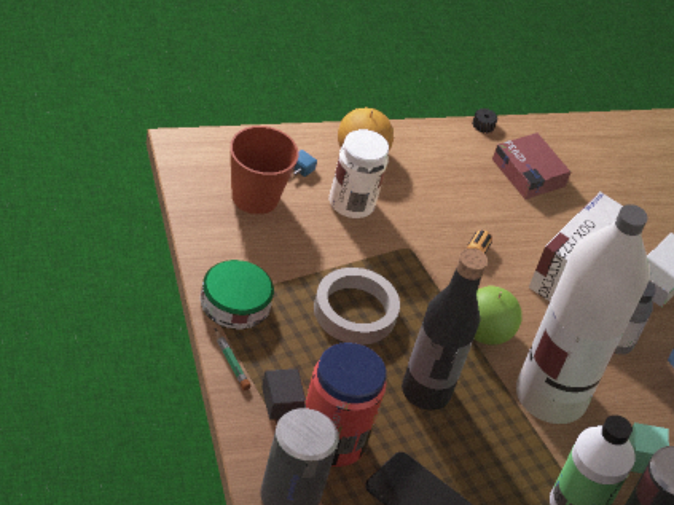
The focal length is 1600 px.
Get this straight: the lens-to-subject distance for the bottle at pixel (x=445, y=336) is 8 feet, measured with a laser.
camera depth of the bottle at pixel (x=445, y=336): 8 feet
